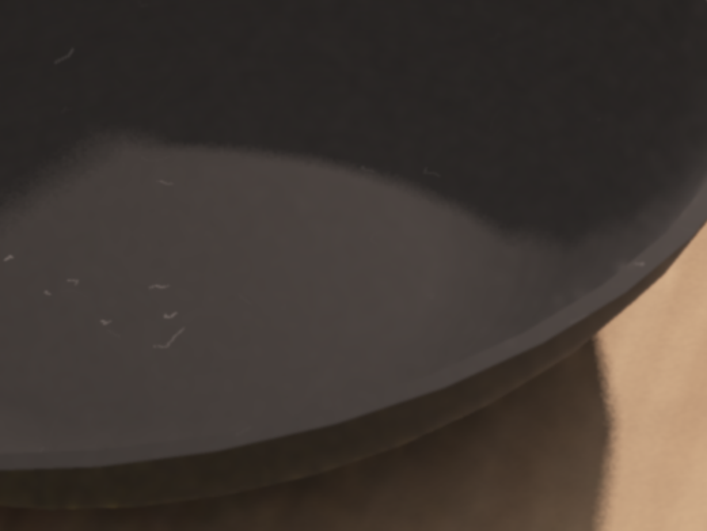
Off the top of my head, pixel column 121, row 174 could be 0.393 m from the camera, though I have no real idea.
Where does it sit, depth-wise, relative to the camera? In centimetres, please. Approximately 48.6 cm
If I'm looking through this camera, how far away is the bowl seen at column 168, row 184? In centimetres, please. Approximately 48.2 cm
